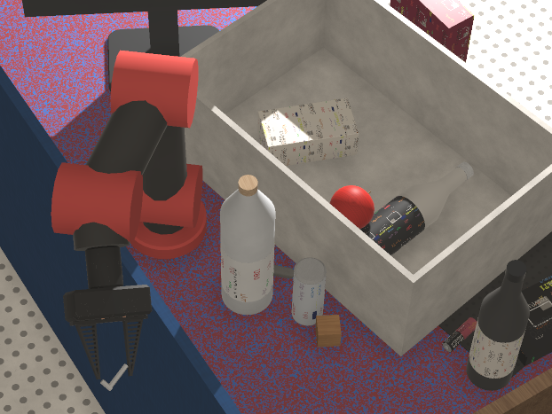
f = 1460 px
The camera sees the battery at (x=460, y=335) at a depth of 8 feet.
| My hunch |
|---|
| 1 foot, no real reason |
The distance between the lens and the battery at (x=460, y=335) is 8 feet.
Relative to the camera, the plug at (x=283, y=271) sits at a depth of 8 feet.
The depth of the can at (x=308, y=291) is 8 feet.
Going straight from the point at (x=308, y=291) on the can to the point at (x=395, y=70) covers 2 feet.
